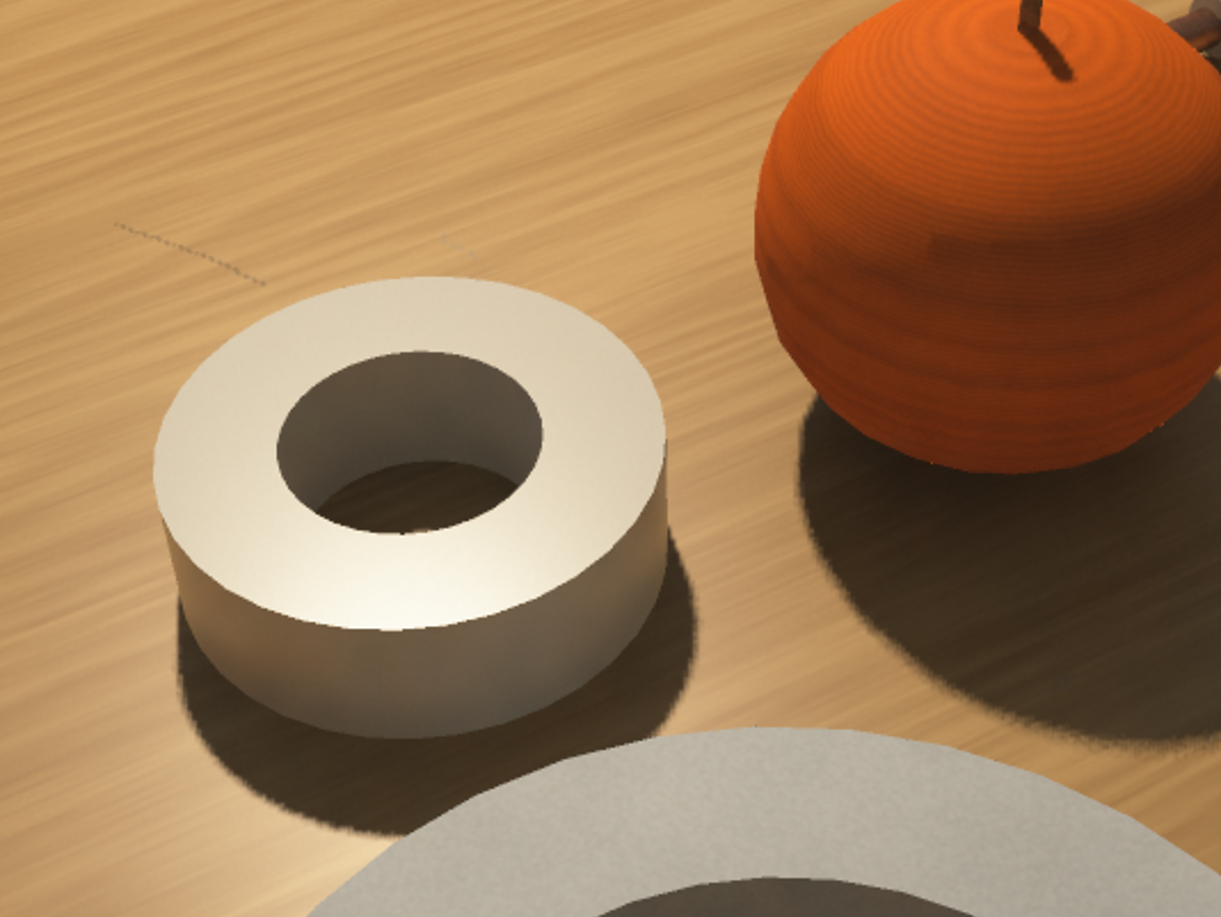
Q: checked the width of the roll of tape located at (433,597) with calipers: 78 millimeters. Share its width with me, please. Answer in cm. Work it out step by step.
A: Actual size ~ 7.8 cm, as given
No estimate is needed, so the answer is 7.8 cm.
